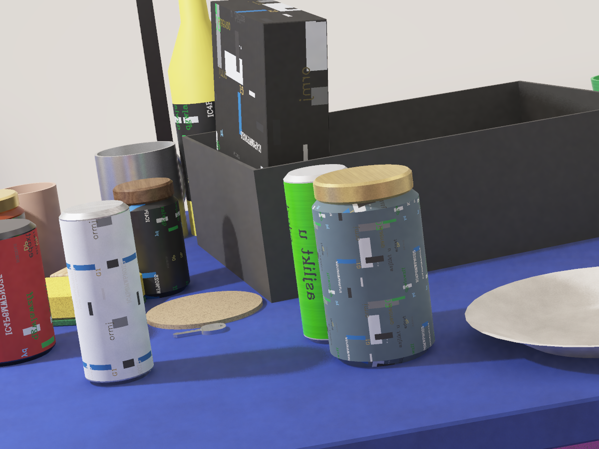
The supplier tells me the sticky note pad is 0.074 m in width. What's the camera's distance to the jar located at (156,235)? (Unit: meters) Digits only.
1.268
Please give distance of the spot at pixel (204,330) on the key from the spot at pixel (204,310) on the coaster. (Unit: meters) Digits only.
0.065
